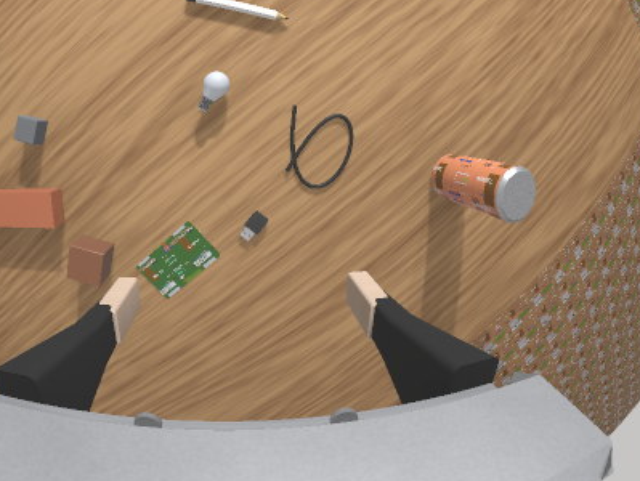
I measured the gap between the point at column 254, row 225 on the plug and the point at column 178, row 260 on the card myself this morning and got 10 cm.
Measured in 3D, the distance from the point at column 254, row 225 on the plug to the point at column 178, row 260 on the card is 10 cm.
